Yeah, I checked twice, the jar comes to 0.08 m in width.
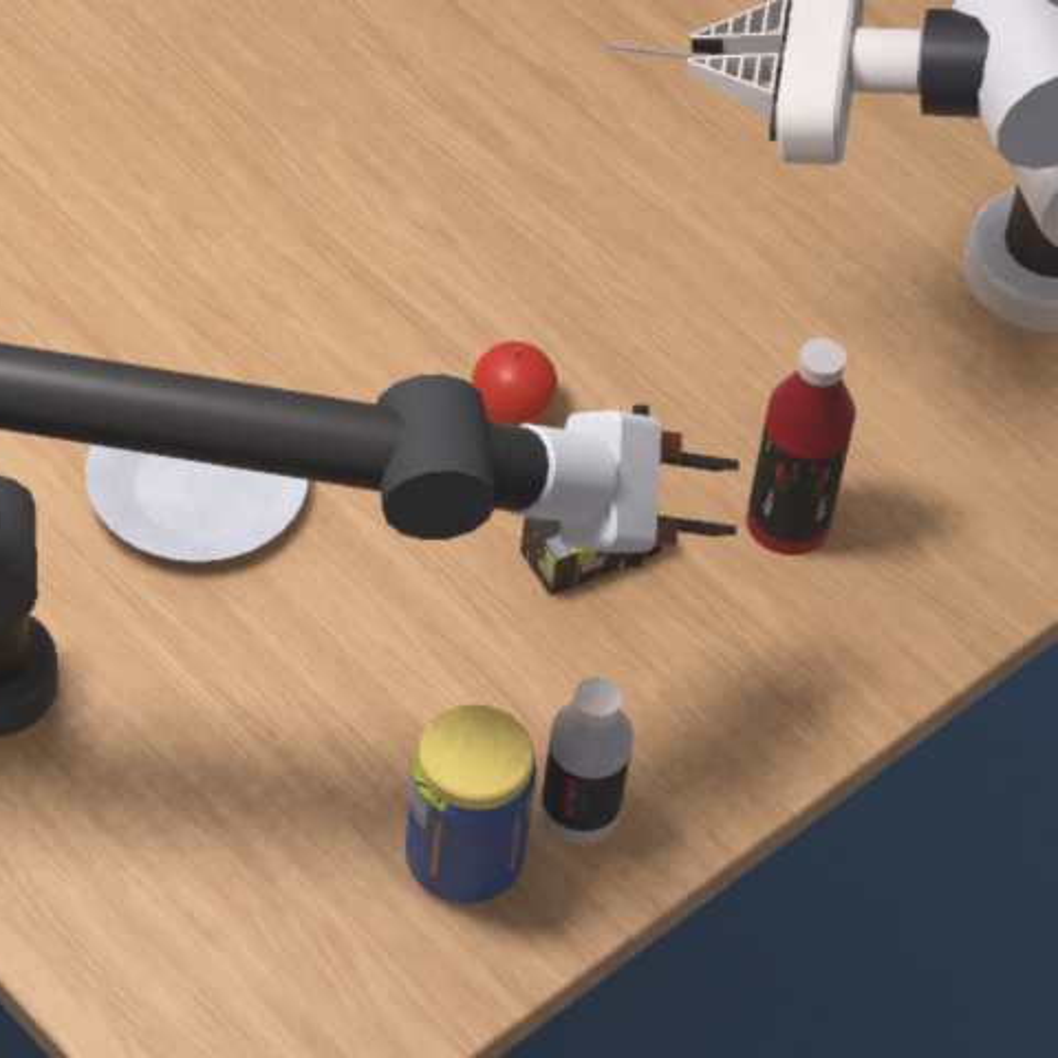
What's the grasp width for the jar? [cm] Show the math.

Real size ≈ 8.0 cm (your figure)
Answer: 8.0 cm
